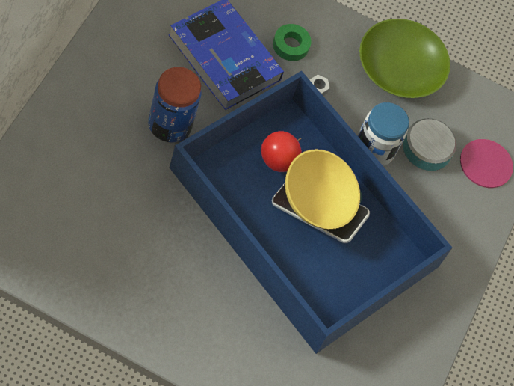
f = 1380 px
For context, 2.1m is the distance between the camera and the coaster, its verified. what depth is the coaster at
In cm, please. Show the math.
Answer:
Distance from the camera ≈ 210.0 cm (your figure)
So the depth is 210.0 cm.
